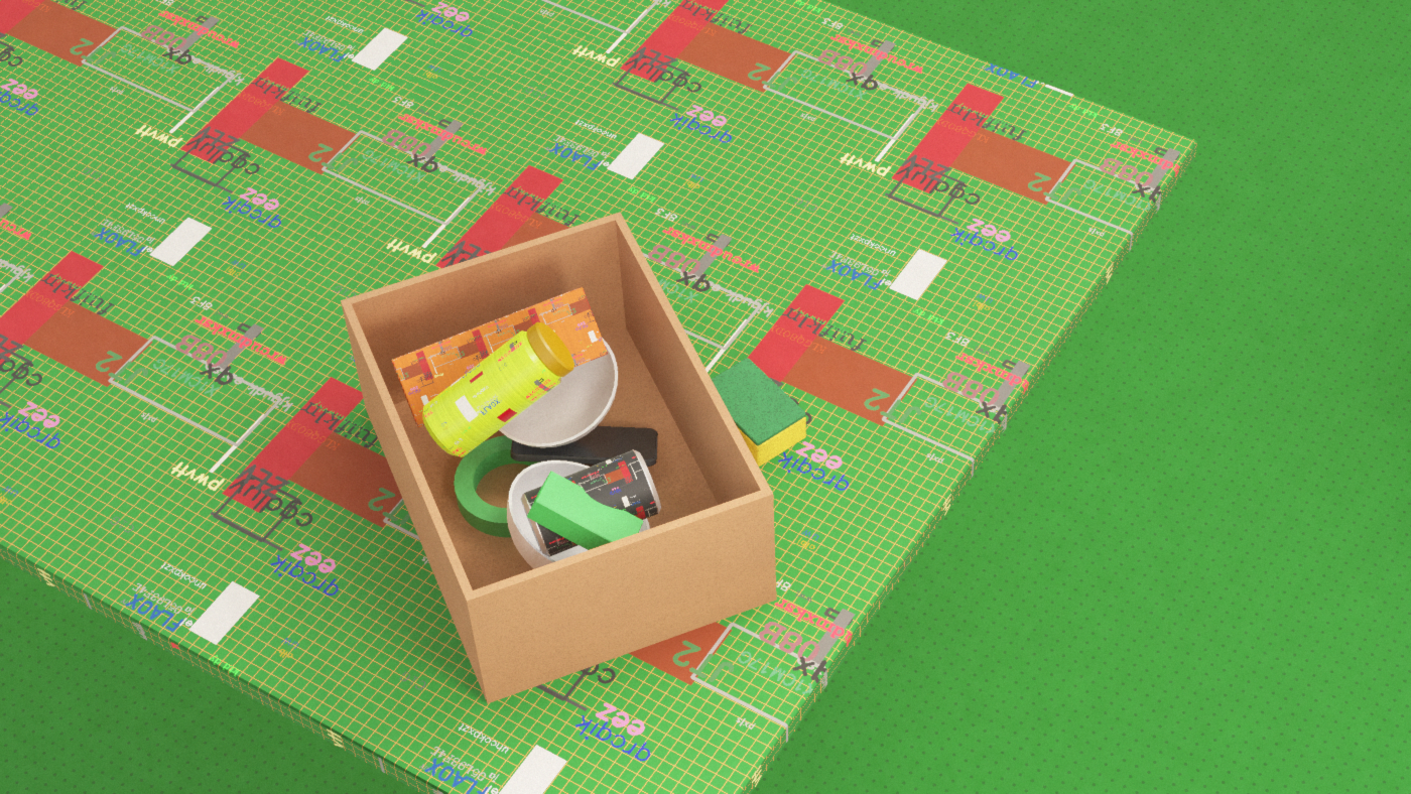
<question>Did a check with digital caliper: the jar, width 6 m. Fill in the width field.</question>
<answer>6 m can't be right. It looks like about 6 centimeters.</answer>
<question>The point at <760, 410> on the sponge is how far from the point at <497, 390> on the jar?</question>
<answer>31 centimeters</answer>
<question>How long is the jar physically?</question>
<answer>15 centimeters</answer>
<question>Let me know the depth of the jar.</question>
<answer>228 centimeters</answer>
